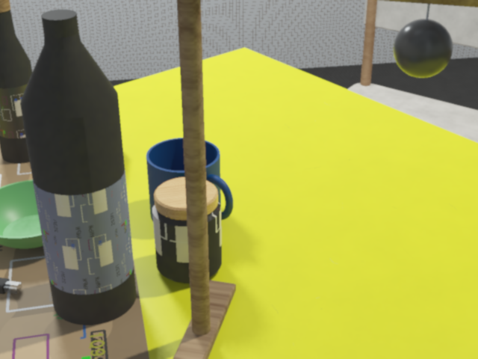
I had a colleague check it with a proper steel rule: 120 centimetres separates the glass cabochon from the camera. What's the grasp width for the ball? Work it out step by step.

Distance from the camera ≈ 53.9 cm
Edges: (393, 48), (452, 48)
Span in pixels = 452 - 393 = 59 px
Focal length ≈ 750 px
True span = distance from the camera * span in pixels / focal length = 53.9 * 59 / 750 = 4.2 cm
